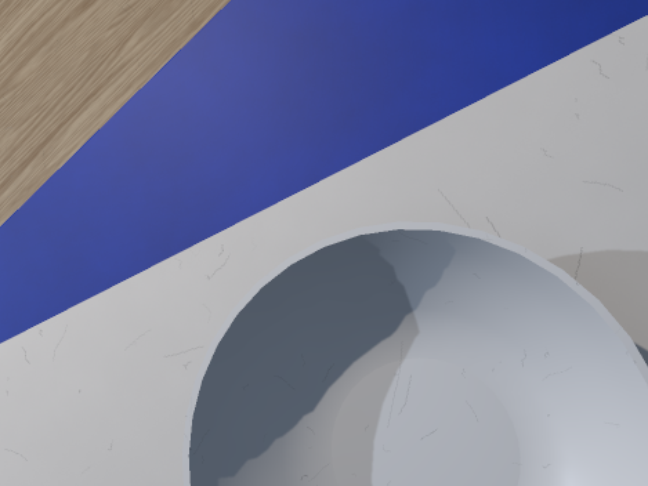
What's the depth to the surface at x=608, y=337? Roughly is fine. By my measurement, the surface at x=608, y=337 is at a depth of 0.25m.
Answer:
0.25m
